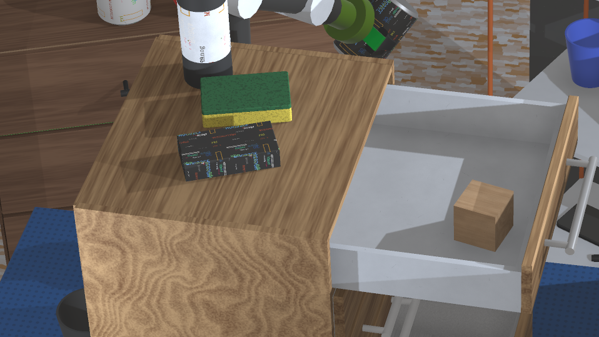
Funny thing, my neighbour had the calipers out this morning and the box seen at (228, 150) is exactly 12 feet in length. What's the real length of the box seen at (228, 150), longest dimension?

12 feet can't be right. It looks like about 0.4 feet.

